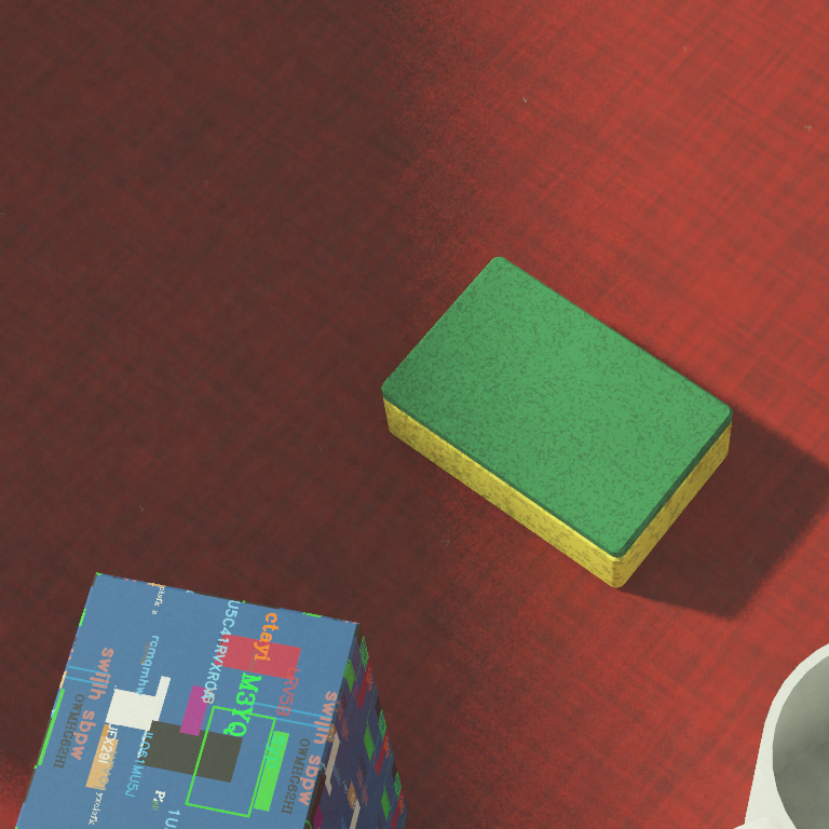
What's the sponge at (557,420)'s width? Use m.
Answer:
0.07 meters
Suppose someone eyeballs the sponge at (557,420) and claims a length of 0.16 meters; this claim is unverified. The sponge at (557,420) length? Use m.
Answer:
0.1 meters
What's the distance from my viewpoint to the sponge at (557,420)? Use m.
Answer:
0.76 meters
